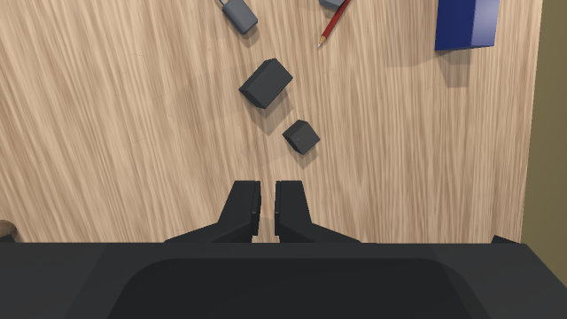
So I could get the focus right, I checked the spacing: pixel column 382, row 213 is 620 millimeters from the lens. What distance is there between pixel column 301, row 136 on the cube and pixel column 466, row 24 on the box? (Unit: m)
0.329 m
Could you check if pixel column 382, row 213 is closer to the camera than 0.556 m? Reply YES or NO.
NO
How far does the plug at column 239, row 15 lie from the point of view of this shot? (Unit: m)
0.425 m
